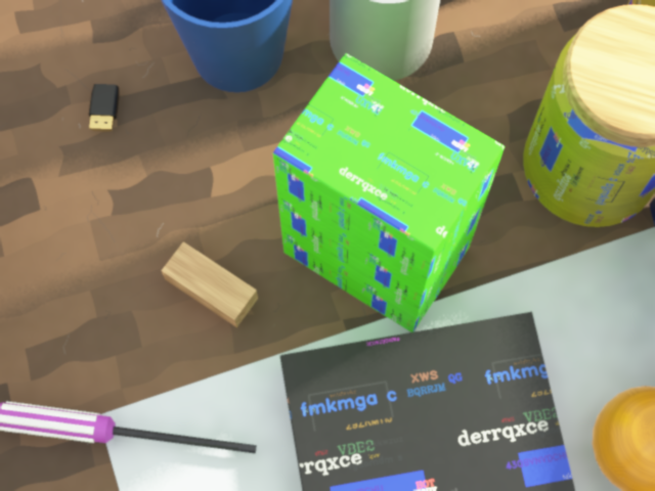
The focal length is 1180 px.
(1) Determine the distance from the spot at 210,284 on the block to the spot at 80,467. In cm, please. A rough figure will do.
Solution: 13
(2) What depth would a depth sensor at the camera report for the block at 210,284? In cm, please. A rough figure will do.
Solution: 71
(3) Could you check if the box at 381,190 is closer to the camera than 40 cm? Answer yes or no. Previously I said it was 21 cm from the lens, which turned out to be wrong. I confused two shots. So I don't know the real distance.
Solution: no
